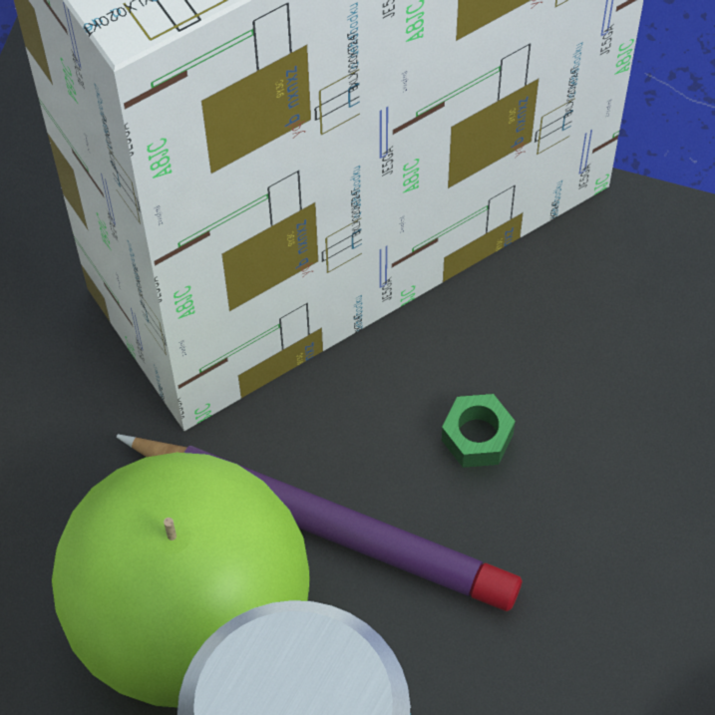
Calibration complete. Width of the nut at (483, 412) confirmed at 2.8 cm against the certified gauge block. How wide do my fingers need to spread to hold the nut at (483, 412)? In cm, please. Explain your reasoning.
True size = 2.8 cm (as stated)
So the width is 2.8 cm.
